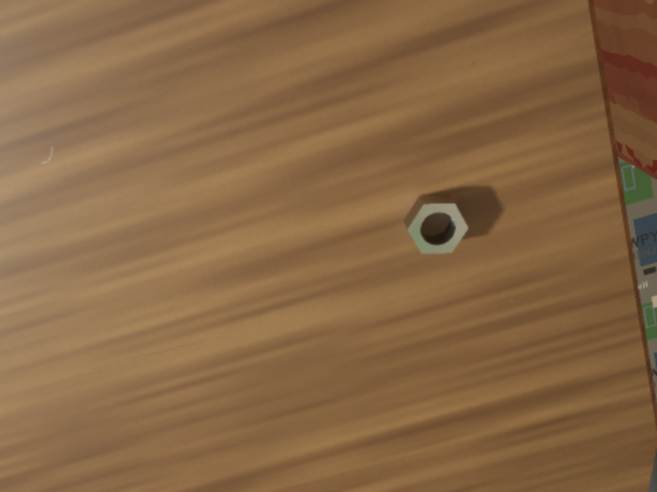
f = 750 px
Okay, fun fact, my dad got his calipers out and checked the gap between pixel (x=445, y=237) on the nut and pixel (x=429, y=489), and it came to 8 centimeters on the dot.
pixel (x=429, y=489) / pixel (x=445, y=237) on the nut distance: 8 centimeters
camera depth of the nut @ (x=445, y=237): 19 centimeters
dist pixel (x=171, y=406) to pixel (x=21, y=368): 4 centimeters
